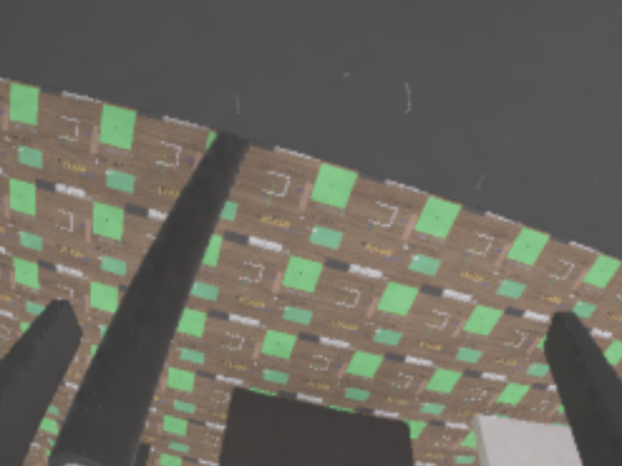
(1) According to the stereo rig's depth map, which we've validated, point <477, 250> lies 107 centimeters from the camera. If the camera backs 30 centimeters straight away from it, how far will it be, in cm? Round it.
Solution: 137 centimeters
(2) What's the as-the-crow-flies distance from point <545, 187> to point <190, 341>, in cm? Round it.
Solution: about 116 centimeters
